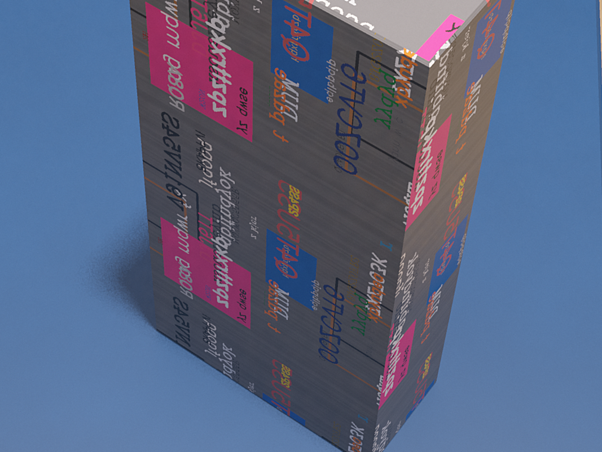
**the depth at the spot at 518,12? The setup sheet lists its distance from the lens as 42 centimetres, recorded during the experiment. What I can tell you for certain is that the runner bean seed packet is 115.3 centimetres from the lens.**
42 centimetres

